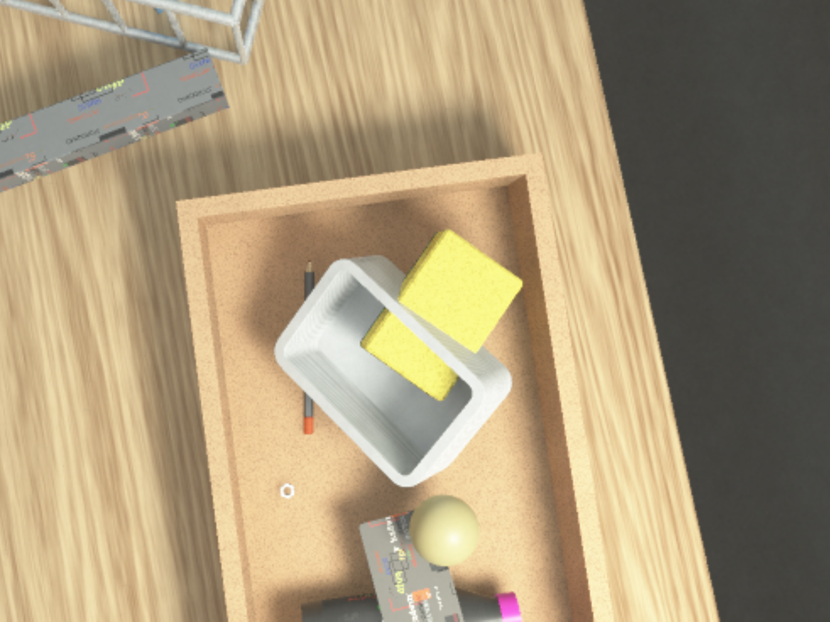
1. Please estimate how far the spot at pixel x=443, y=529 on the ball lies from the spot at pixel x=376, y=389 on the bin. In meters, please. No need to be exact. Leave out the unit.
0.12
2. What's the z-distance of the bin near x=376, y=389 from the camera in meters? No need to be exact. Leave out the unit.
0.82
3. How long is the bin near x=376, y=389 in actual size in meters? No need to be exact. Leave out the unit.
0.15
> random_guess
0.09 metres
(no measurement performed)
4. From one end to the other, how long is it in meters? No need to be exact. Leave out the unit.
0.15
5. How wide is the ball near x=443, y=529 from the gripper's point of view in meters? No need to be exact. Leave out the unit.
0.05
